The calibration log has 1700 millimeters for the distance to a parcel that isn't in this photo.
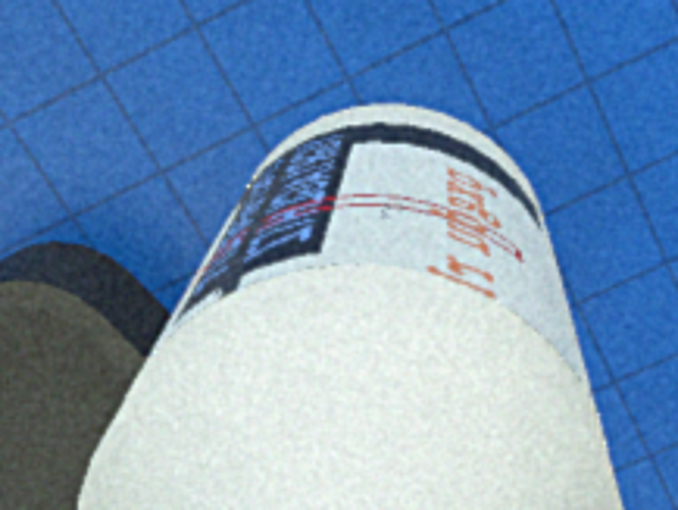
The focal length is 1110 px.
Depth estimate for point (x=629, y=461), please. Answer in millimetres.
226
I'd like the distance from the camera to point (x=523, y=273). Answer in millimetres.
144
